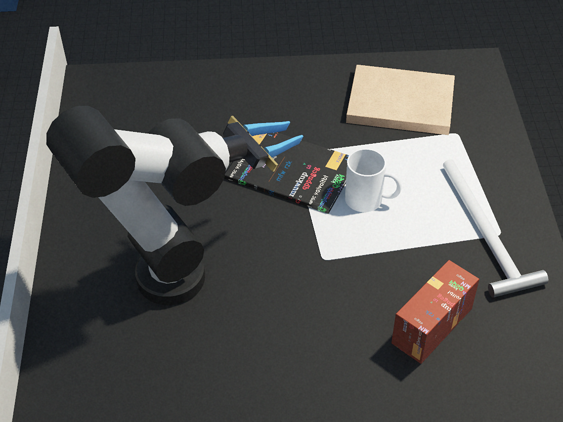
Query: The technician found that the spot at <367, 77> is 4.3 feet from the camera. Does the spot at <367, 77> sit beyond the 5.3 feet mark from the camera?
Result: no
